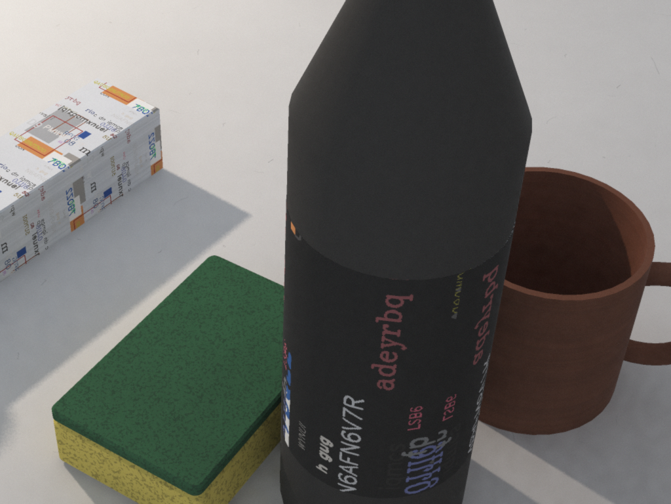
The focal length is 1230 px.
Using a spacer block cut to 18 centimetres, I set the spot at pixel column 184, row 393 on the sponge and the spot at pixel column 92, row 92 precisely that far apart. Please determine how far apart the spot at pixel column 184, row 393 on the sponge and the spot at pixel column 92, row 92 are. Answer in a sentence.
The spot at pixel column 184, row 393 on the sponge and the spot at pixel column 92, row 92 are 18 centimetres apart.
